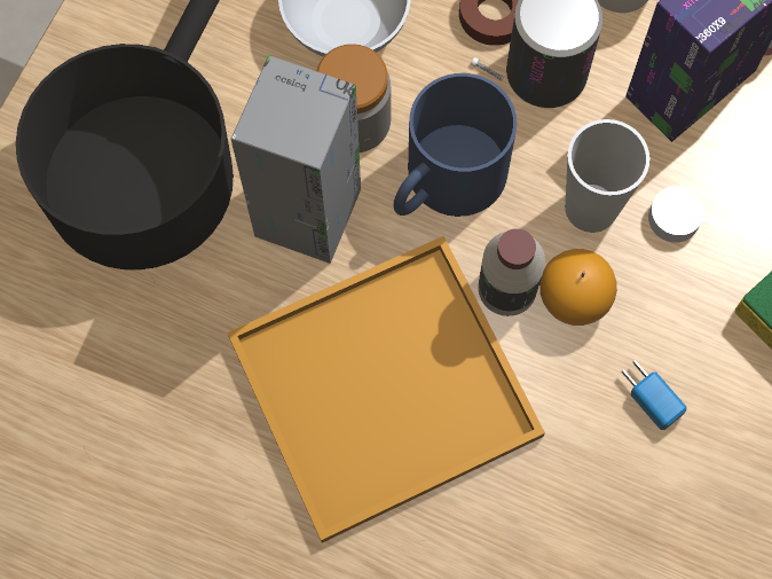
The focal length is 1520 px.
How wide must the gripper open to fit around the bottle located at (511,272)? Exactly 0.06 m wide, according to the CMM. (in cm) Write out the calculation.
True size ≈ 6.0 cm, as given
So the width is 6.0 cm.
